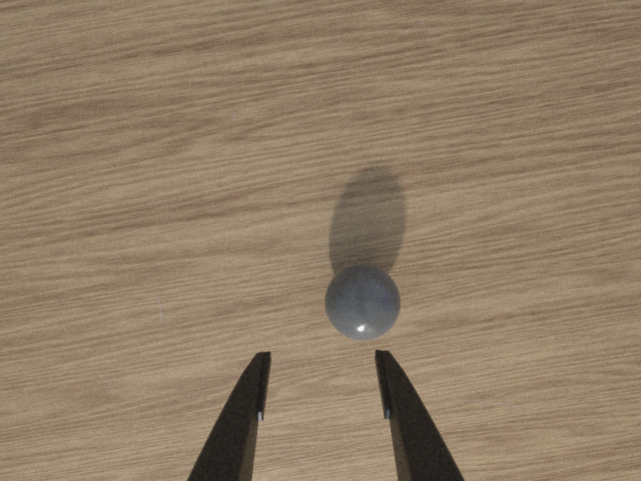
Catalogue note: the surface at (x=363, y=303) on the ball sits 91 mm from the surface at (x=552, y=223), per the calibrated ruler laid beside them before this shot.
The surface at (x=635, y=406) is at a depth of 234 mm.
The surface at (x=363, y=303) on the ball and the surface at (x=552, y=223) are 91 mm apart.
